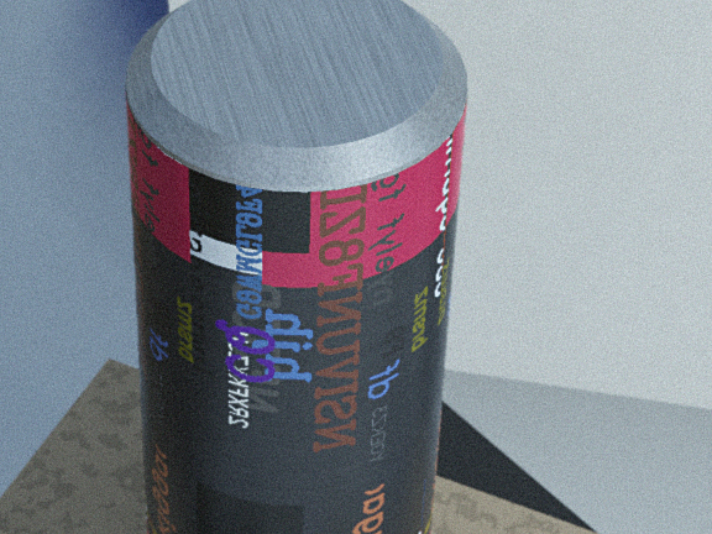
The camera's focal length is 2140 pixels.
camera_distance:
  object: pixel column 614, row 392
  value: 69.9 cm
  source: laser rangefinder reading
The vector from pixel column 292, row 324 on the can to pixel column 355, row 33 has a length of 4.6 cm.
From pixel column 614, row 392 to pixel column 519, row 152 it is 10.1 cm.
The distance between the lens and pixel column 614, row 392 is 69.9 cm.
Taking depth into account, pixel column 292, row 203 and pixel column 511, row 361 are 39.1 cm apart.
